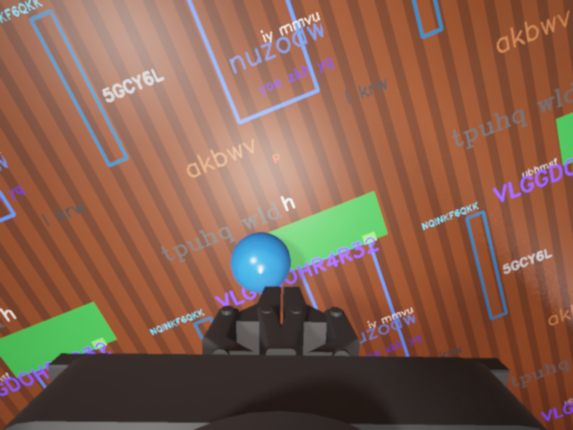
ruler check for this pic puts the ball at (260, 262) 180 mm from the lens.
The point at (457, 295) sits 240 mm from the camera.
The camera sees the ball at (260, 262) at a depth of 180 mm.
